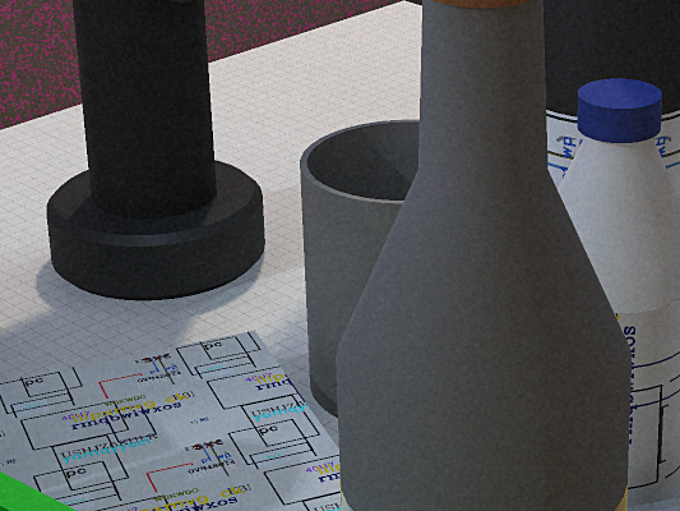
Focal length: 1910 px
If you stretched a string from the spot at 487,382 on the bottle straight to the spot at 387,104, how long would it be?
720 millimeters

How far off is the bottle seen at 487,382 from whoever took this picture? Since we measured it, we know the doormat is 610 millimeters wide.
455 millimeters

